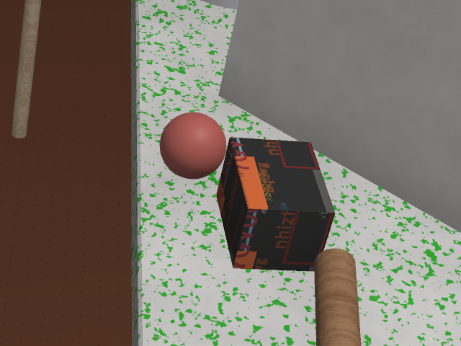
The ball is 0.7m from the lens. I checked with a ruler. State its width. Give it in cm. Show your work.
Depth ≈ 70.0 cm, as given
Opposite edges: (160, 145), (225, 145)
Size in pixels = 225 - 160 = 65 px
Focal length ≈ 1230 px
Real size = depth · size in pixels / focal length = 70.0 · 65 / 1230 = 3.7 cm
